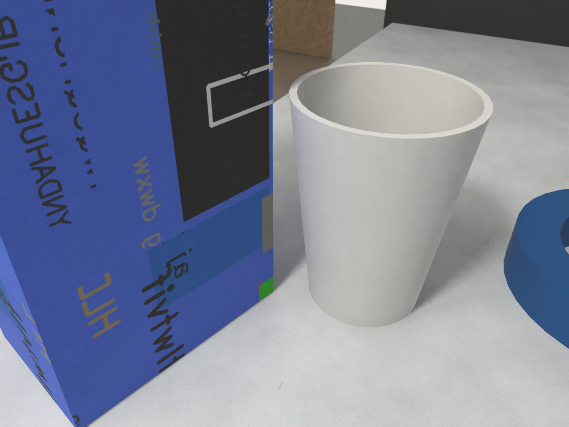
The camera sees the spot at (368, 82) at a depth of 220 mm.
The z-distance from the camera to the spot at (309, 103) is 208 mm.
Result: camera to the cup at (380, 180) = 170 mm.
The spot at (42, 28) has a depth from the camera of 117 mm.
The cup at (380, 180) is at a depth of 170 mm.
